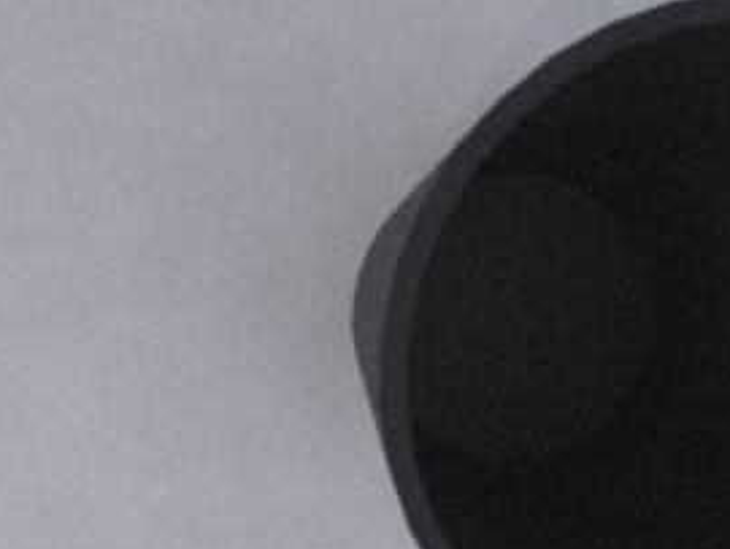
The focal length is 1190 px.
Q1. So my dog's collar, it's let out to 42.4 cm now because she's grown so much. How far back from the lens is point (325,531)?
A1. 21.8 cm.

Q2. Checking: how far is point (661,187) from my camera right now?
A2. 20.2 cm.

